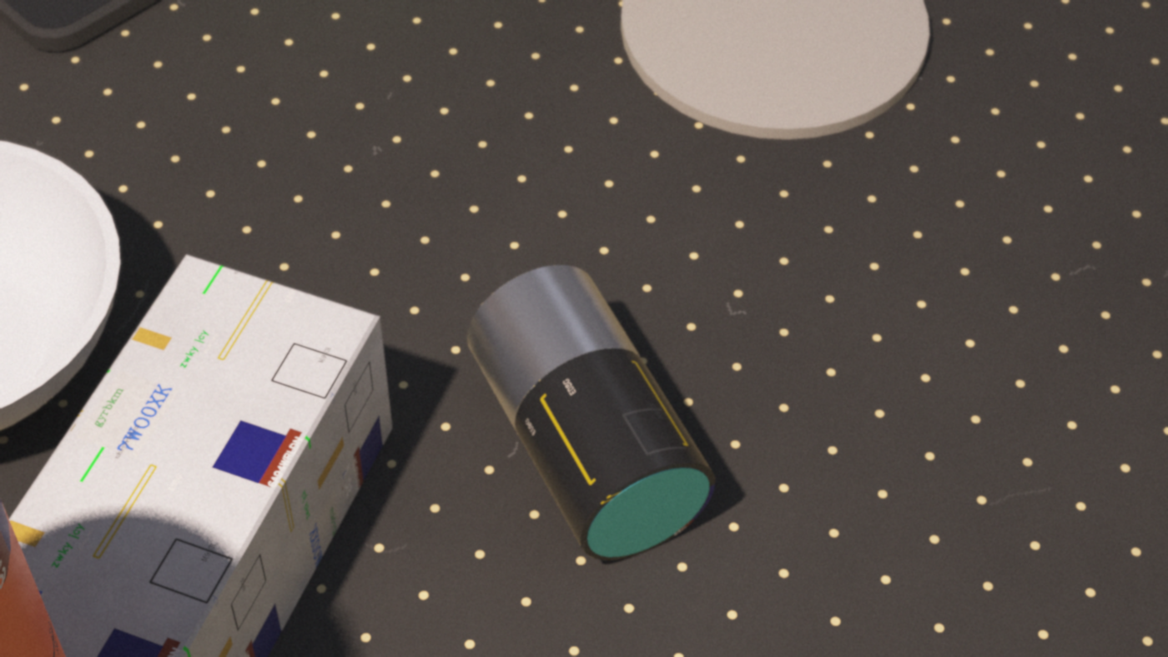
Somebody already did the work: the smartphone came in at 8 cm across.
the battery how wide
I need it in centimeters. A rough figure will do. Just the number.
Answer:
3
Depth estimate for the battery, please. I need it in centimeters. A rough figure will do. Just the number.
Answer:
42
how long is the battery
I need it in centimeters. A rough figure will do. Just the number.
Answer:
7
